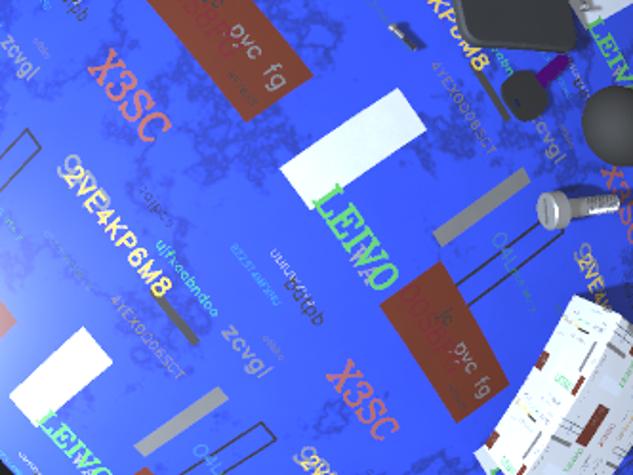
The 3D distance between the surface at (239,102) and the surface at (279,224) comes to 5.9 centimeters.
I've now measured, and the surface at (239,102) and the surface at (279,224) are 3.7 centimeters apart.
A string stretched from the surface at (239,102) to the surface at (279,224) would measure 3.7 centimeters.
